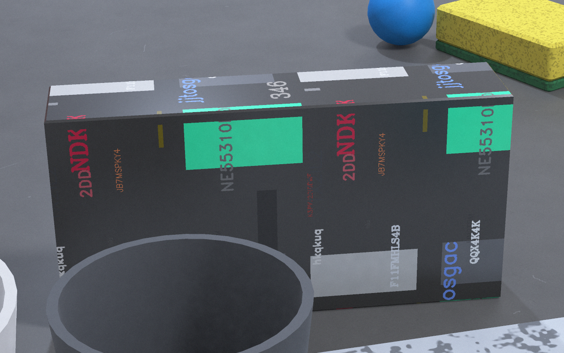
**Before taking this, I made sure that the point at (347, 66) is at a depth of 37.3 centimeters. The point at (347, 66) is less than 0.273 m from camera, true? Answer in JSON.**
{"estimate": false}

